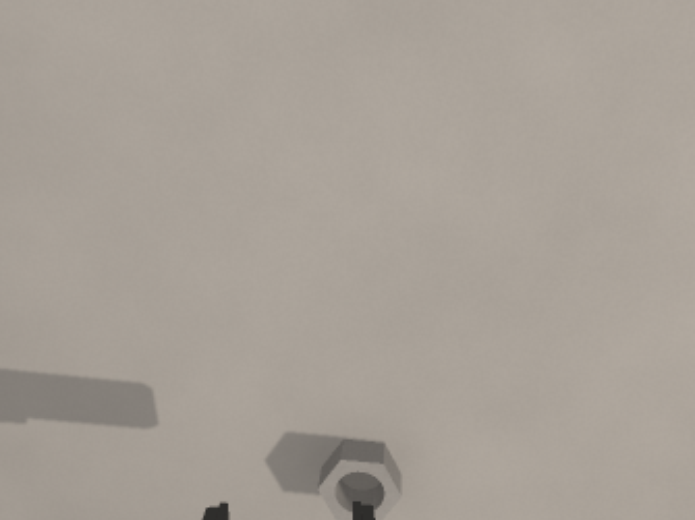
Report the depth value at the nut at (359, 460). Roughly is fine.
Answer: 16 centimetres
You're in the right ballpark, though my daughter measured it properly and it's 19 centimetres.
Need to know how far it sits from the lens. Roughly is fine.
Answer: 19 centimetres
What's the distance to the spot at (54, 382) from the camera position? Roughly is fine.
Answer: 20 centimetres
